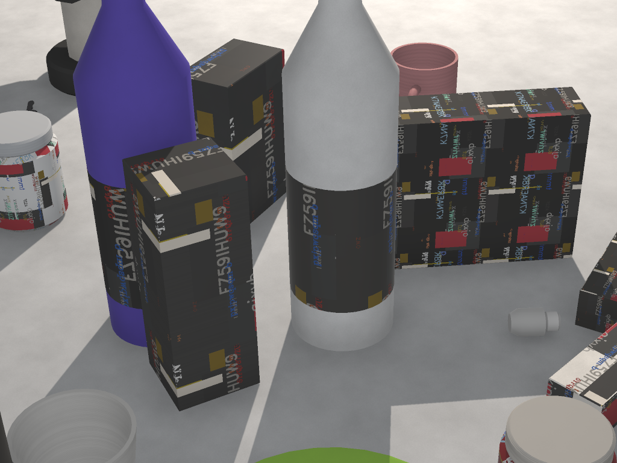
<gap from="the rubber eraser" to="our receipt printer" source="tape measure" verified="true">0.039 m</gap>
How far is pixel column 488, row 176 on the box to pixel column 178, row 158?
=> 0.302 m
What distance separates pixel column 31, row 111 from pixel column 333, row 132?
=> 0.405 m
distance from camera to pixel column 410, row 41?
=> 1.427 m
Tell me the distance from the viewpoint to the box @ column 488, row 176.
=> 0.937 m
